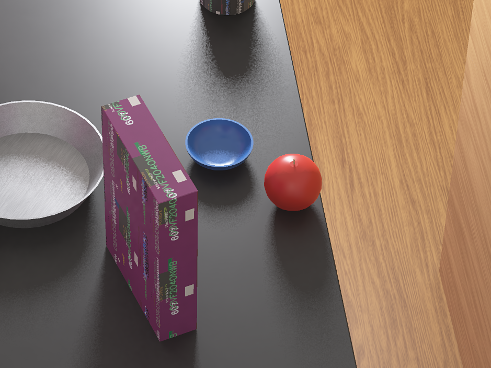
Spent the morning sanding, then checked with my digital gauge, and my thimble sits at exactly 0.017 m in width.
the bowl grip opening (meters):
0.1
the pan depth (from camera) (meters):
3.38
